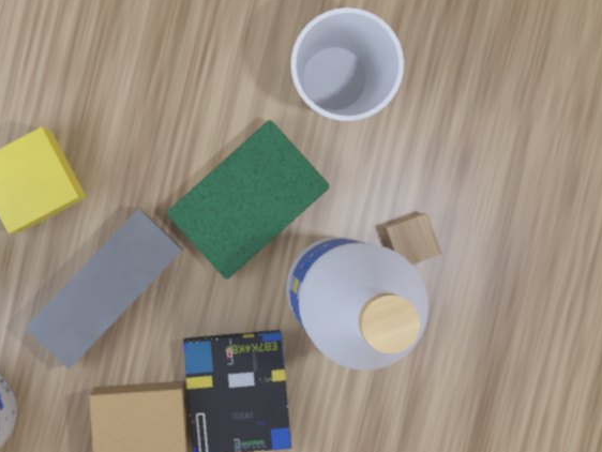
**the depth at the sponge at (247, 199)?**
94 cm

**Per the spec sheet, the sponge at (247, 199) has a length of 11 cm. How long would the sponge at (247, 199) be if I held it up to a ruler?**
11 cm

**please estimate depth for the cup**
104 cm

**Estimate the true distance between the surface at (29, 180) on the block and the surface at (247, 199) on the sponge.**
17 cm

